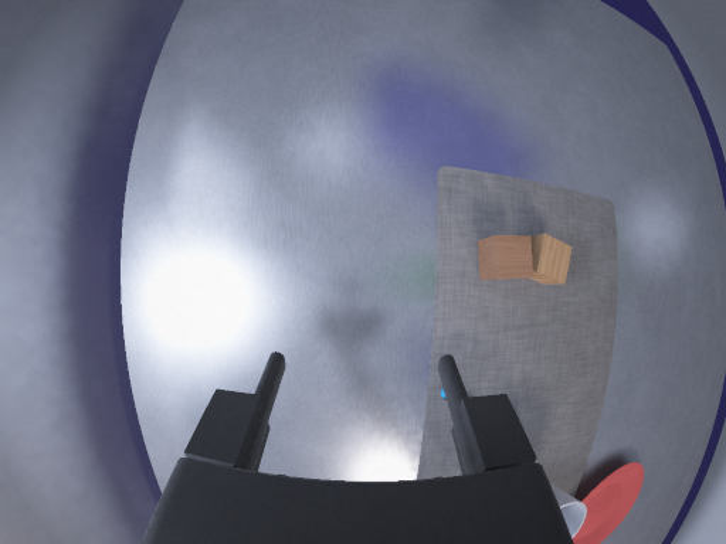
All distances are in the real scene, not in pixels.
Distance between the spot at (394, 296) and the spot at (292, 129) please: Measured point to point, the spot at (394, 296) and the spot at (292, 129) are 185 mm apart.
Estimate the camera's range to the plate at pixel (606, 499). Seen from the camera, the plate at pixel (606, 499) lies at a depth of 255 mm.
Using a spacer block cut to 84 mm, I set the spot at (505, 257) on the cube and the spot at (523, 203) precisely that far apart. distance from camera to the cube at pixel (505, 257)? The distance from the camera to the cube at pixel (505, 257) is 225 mm.
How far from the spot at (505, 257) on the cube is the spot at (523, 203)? In the real scene, the spot at (505, 257) on the cube and the spot at (523, 203) are separated by 84 mm, point to point.
